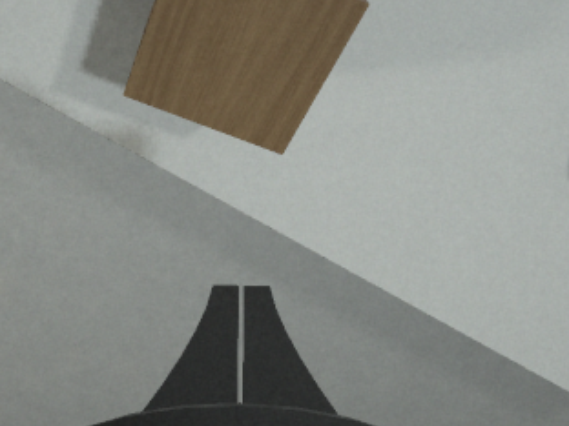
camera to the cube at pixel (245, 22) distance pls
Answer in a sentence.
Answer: The range from the camera to the cube at pixel (245, 22) is 185 mm.
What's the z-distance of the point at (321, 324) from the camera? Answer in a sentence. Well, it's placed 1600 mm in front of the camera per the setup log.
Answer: The range from the camera to the point at (321, 324) is 1600 mm.
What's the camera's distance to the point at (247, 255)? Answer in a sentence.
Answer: The z-distance from the camera to the point at (247, 255) is 1431 mm.
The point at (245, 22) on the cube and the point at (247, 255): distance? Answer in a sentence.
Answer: The vector from the point at (245, 22) on the cube to the point at (247, 255) has a length of 1258 mm.
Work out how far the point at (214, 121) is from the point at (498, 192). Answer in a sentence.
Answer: The distance from the point at (214, 121) to the point at (498, 192) is 170 mm.
